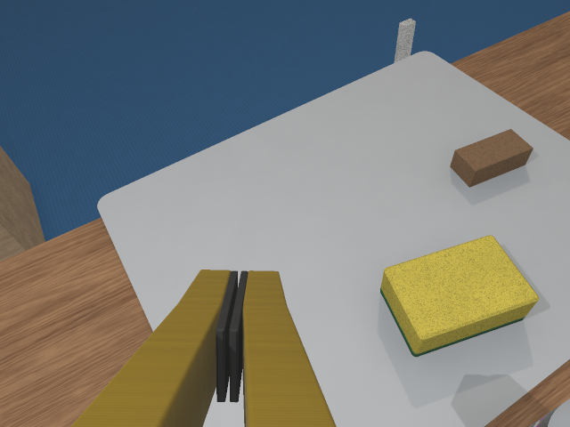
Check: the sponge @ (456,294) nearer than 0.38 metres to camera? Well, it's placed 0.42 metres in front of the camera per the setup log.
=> Nope
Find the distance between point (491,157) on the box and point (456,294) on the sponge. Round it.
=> 0.21 metres
